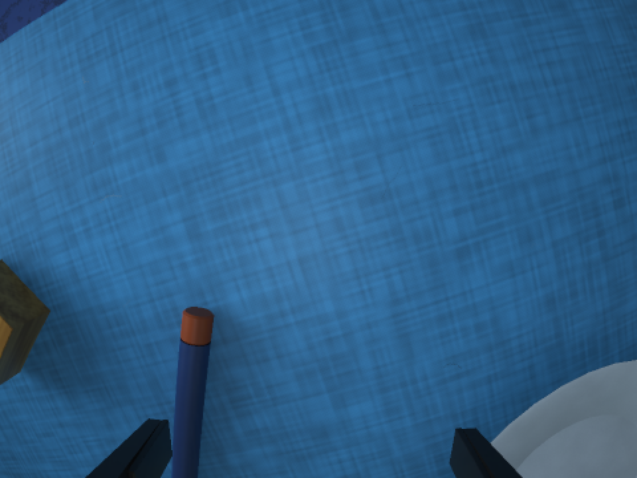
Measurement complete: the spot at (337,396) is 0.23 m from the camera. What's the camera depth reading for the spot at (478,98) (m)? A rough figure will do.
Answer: 0.21 m
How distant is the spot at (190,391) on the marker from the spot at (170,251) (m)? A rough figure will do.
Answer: 0.08 m
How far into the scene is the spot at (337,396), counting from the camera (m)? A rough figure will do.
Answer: 0.23 m
